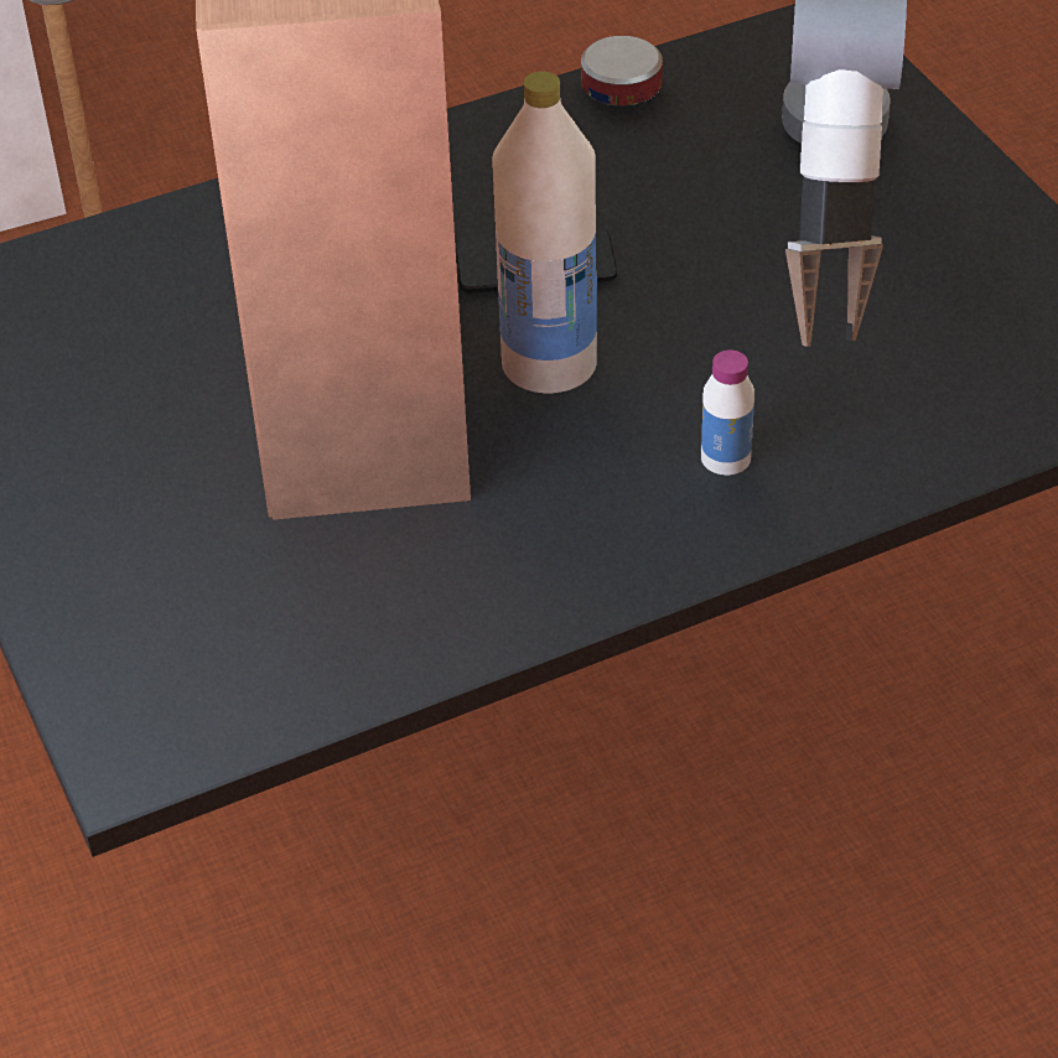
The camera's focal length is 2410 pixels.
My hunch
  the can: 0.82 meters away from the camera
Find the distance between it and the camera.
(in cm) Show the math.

Actual span: about 8.3 cm
Edge pixels: (581, 71), (662, 71)
Apparent span = 662 - 581 = 81 px
Depth = focal length * actual span / apparent span = 2410 * 8.3 / 81 = 247.0 cm
